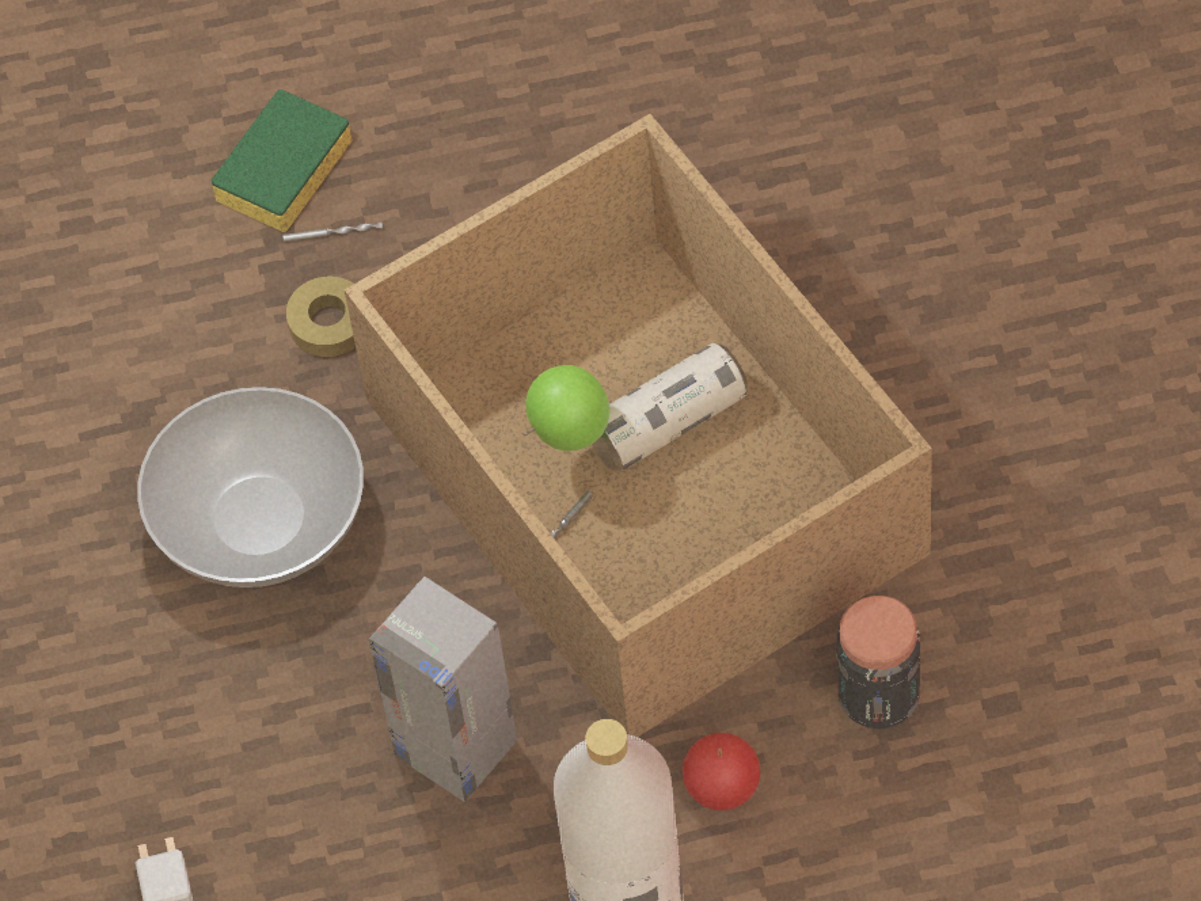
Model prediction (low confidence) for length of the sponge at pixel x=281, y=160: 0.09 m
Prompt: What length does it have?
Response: Approx. 0.12 m

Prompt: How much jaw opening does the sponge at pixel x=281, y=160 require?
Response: Approx. 0.08 m

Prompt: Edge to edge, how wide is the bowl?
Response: Approx. 0.18 m

